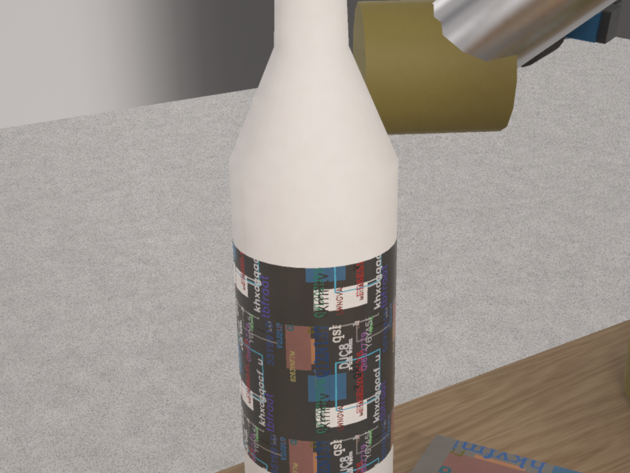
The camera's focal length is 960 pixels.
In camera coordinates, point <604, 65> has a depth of 545 cm.
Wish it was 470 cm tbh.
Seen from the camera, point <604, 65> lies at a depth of 545 cm.
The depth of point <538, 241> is 308 cm.
